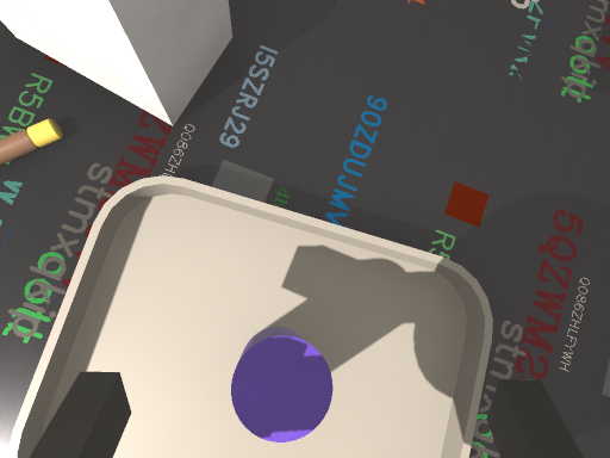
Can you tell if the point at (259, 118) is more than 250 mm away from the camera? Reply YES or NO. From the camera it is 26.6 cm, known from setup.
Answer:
YES
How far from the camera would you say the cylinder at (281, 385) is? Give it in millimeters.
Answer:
170 mm
